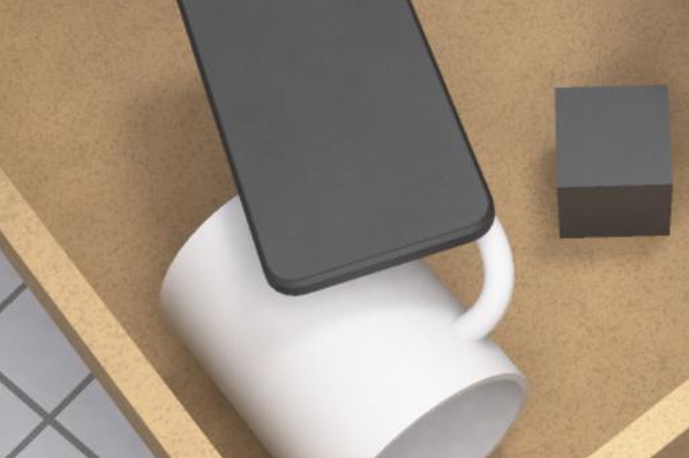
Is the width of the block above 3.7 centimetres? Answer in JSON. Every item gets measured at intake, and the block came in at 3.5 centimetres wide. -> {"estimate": false}
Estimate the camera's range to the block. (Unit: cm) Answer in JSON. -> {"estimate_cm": 57.9}
